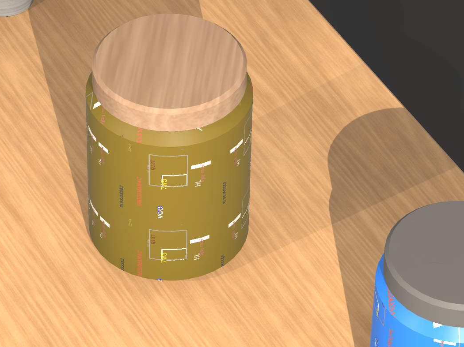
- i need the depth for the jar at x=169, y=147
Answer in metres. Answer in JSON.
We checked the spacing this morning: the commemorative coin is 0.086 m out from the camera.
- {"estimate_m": 1.3}
